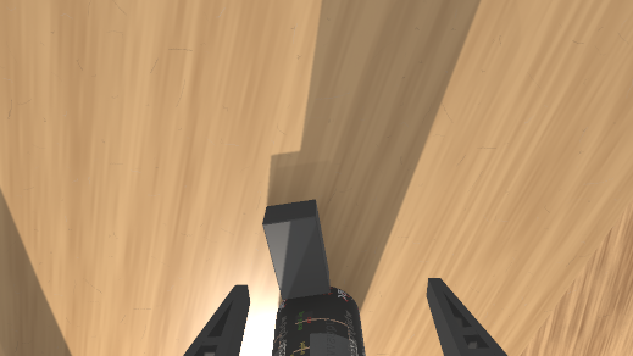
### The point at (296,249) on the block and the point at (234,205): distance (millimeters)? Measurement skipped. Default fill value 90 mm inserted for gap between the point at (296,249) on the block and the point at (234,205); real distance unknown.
~43 mm.

